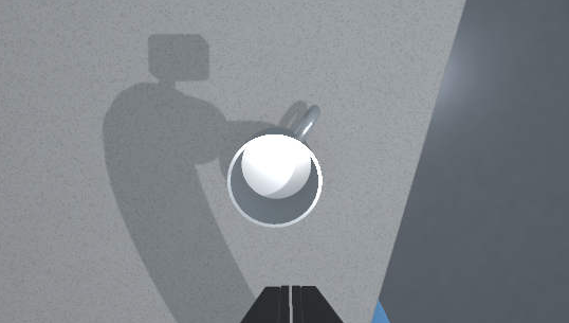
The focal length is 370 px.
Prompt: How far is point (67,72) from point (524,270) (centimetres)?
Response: Around 166 centimetres, point to point.

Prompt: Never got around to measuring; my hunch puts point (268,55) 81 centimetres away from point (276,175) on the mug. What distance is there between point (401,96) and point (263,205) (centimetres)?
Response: About 20 centimetres.

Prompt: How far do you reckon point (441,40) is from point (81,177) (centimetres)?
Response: I get 43 centimetres.

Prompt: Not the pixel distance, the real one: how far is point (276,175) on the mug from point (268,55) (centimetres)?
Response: My estimate is 13 centimetres.

